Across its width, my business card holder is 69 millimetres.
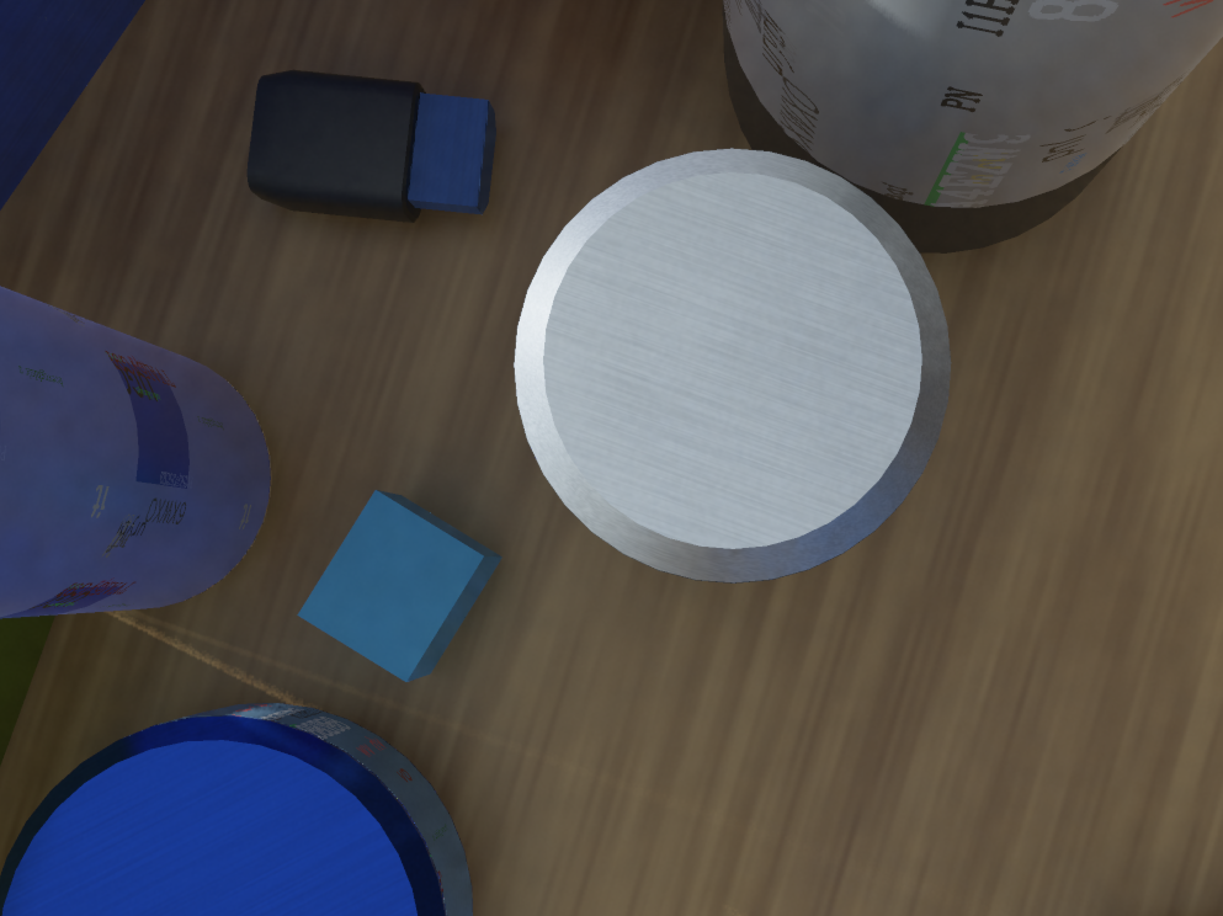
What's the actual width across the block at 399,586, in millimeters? 28 millimetres.
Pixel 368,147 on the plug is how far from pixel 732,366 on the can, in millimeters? 151 millimetres.
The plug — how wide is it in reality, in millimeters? 27 millimetres.
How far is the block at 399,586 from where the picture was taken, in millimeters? 287 millimetres.
